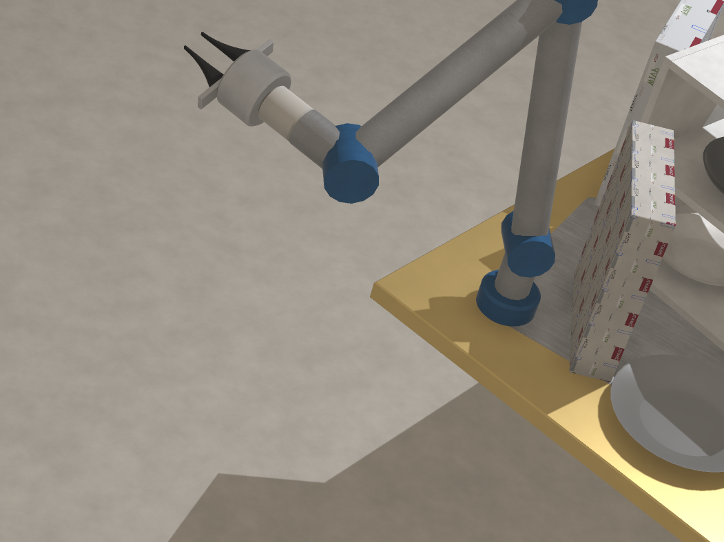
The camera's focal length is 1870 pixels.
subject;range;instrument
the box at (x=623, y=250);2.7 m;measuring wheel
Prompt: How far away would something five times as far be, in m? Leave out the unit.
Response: 13.5

